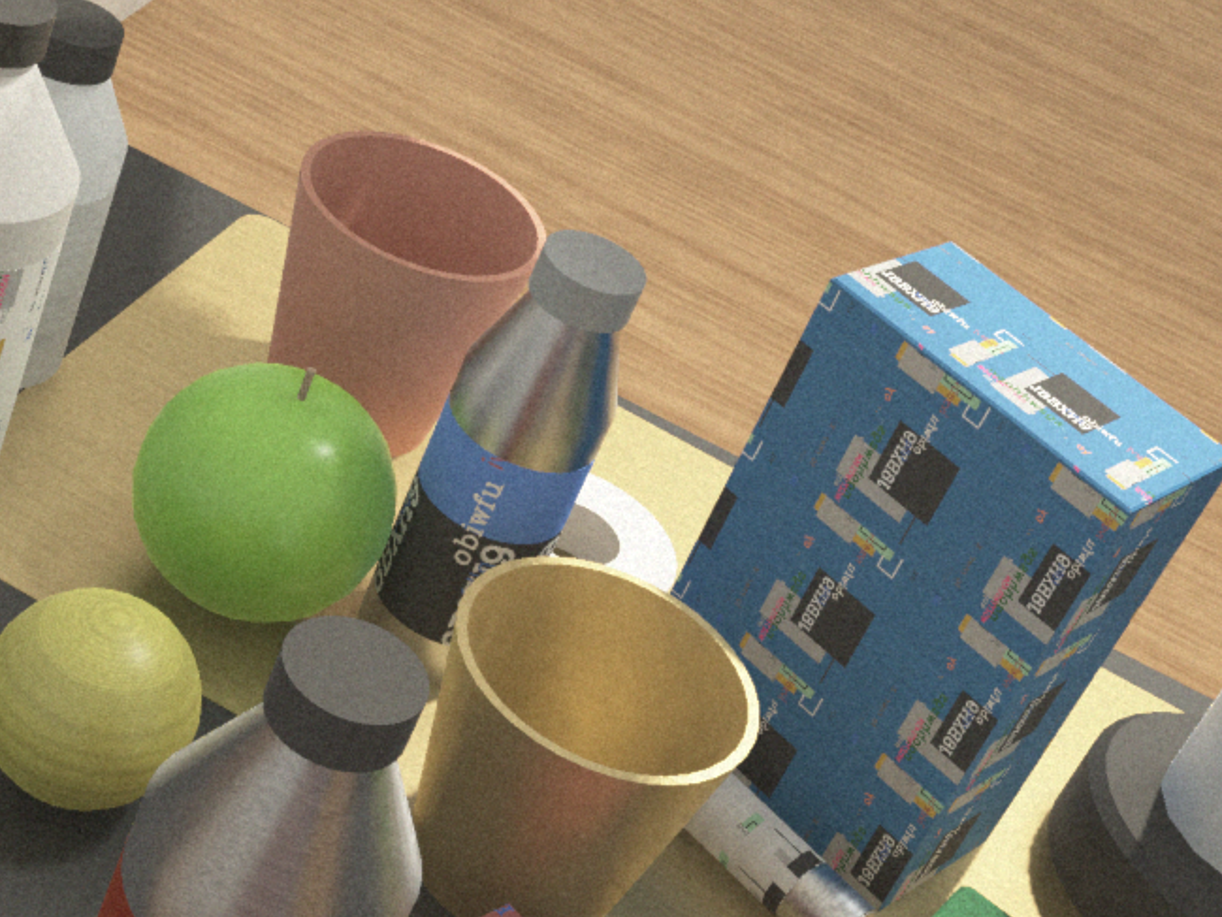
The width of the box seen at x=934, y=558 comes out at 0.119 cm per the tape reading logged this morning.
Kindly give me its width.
0.119 cm can't be right. It looks like about 0.119 m.
